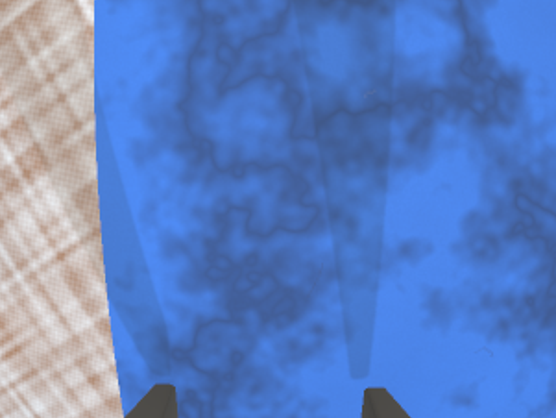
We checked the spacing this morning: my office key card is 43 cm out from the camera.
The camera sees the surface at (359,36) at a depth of 11 cm.
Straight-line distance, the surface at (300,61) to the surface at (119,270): 7 cm.
